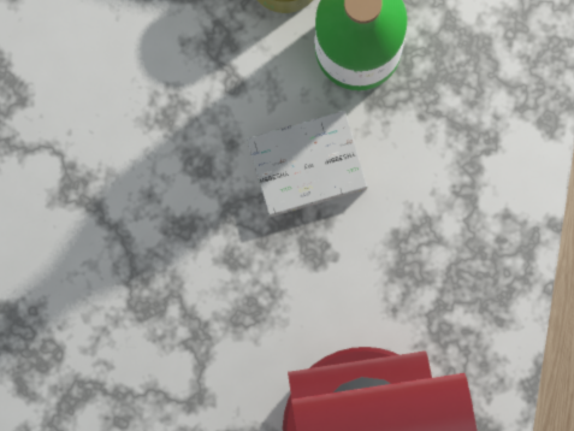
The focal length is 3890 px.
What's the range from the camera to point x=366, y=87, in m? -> About 3.37 meters from the camera.
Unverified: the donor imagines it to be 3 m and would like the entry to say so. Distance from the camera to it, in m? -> Roughly 3.37 meters.
